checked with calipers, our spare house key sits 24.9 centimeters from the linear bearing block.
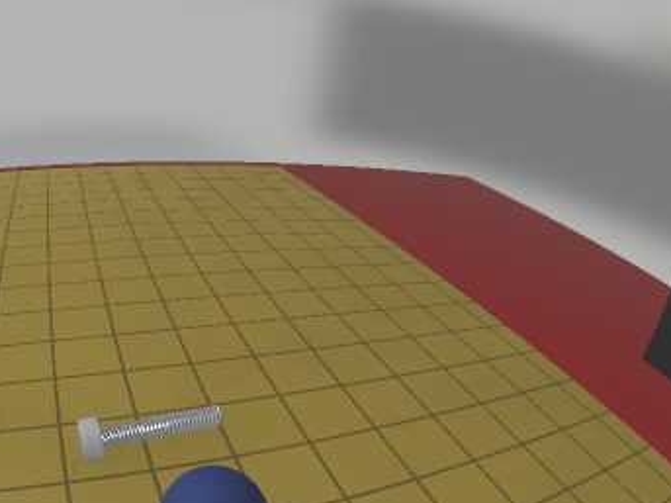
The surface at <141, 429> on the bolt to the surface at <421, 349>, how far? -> 19.8 centimeters.
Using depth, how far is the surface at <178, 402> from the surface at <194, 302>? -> 10.9 centimeters.
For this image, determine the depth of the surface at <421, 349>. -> 34.8 centimeters.
